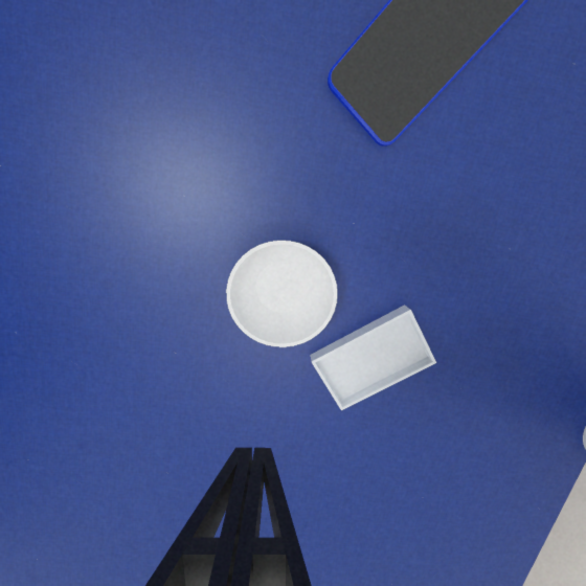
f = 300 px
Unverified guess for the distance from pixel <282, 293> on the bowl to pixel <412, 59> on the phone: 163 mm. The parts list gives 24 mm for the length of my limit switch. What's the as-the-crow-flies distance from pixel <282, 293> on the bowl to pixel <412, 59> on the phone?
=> approximately 222 mm
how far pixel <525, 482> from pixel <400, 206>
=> approximately 383 mm
